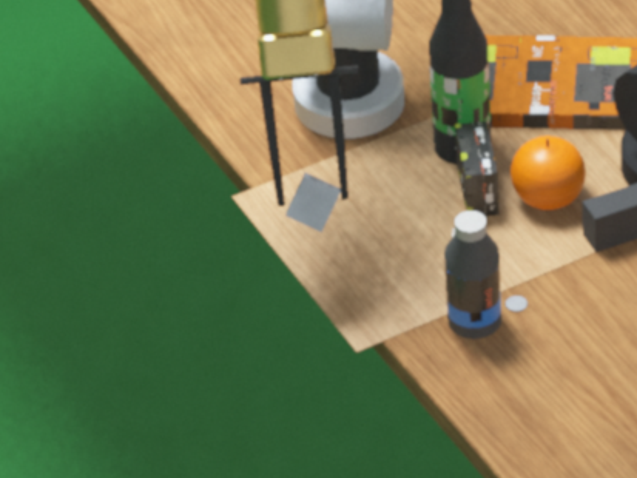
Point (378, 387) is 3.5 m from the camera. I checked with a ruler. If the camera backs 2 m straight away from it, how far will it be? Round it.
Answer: 5.5 m
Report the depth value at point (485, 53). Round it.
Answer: Around 2.6 m
